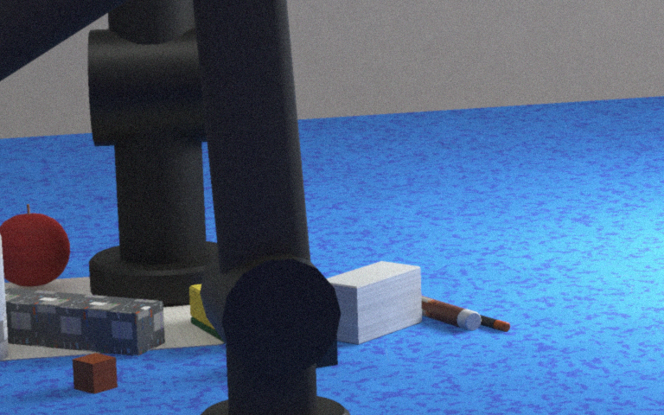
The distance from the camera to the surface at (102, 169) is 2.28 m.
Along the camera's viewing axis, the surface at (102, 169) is 2.28 m out.
